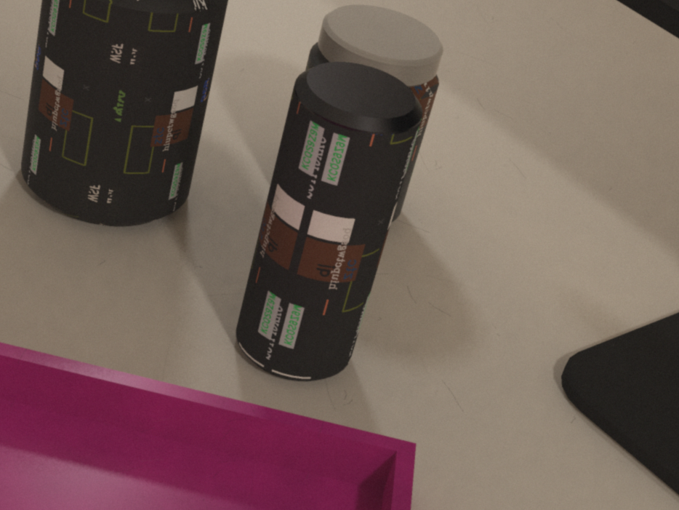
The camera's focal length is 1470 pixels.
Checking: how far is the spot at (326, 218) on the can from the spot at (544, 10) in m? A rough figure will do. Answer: 0.52 m
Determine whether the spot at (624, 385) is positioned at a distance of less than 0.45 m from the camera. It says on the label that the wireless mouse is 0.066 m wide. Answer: No
